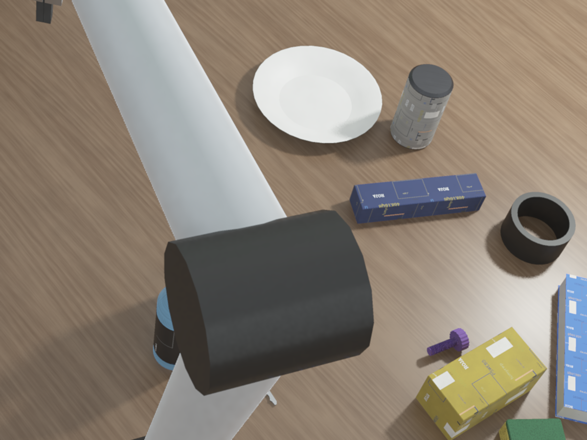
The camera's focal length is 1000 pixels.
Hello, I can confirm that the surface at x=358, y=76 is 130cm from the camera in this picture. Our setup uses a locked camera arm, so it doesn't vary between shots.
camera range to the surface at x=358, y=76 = 130cm.
